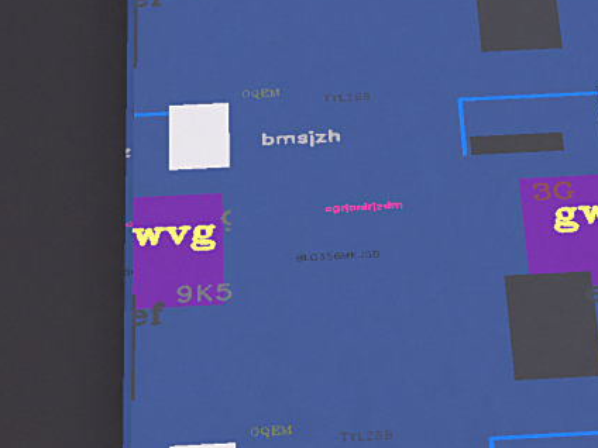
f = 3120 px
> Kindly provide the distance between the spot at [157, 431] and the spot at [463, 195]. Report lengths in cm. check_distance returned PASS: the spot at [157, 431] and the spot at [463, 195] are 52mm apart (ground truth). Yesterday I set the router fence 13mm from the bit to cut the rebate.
5.2 centimeters.
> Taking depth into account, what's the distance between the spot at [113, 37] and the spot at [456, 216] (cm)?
7.6 centimeters.
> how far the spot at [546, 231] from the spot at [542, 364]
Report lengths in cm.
2.1 centimeters.
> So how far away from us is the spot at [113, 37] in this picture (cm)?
44.4 centimeters.
